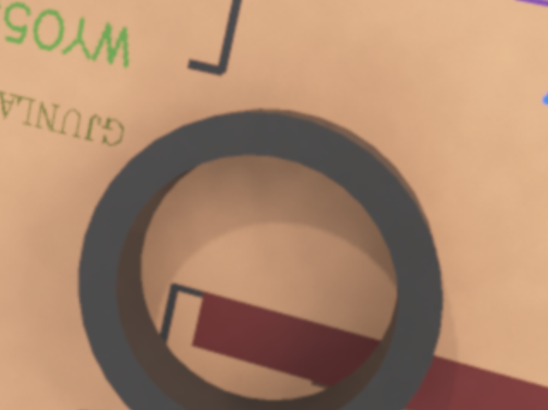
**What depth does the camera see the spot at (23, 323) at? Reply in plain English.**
The spot at (23, 323) has a depth from the camera of 261mm.

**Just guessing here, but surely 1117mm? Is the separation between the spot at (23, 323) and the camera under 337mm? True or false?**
true

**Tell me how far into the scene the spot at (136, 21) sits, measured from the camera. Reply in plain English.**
Relative to the camera, the spot at (136, 21) sits at a depth of 241mm.

